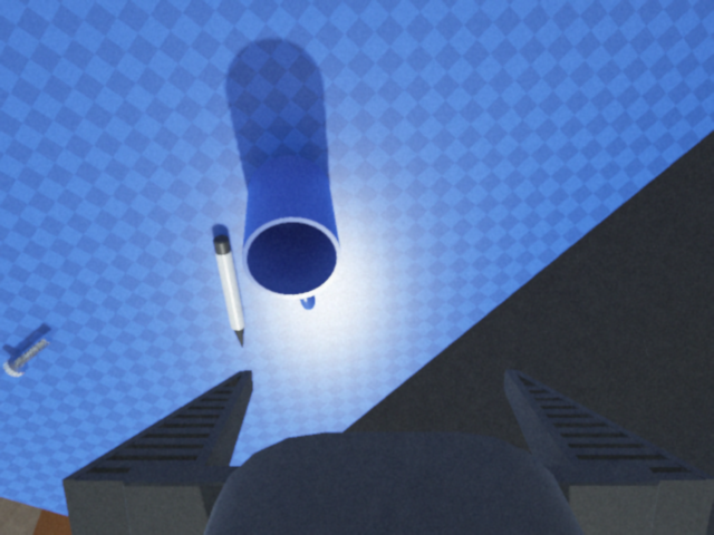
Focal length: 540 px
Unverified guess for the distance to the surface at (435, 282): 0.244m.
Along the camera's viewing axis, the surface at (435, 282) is 0.512m out.
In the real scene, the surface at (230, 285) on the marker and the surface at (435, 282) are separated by 0.188m, point to point.
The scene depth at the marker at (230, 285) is 0.469m.
